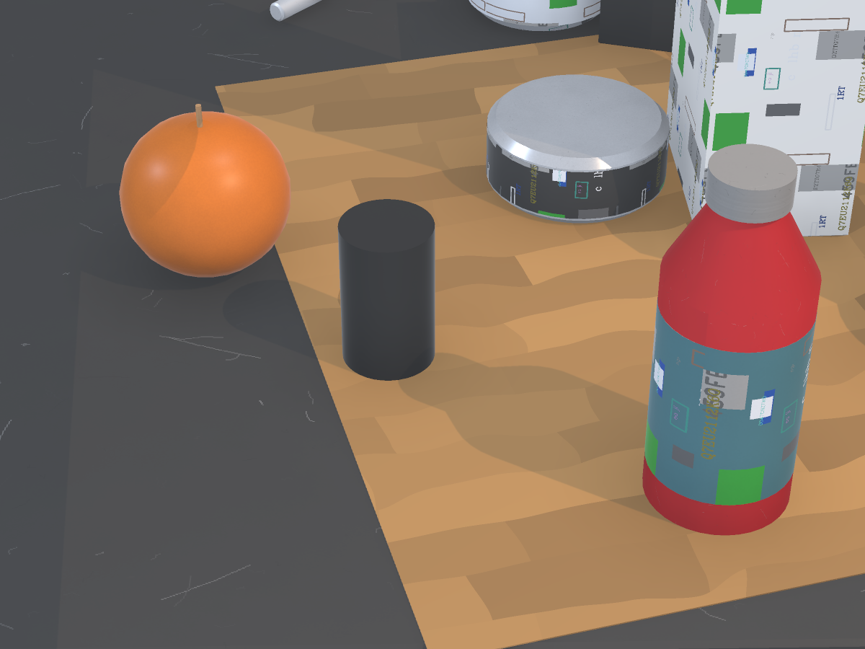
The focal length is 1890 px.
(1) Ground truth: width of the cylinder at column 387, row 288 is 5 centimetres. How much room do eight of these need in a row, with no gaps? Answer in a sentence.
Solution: That comes to 40 centimetres.
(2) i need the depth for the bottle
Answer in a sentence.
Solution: That's 86.3 centimetres.
